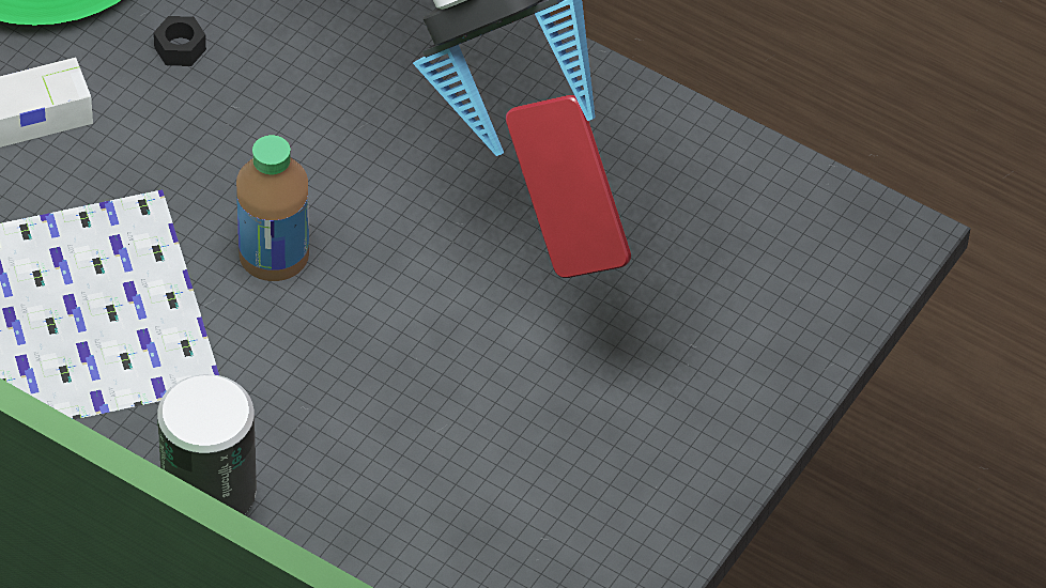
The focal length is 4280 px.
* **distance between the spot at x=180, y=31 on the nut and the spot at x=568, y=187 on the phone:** 47 cm
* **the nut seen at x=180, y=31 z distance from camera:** 366 cm
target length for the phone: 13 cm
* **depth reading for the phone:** 333 cm
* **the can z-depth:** 326 cm
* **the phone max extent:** 14 cm
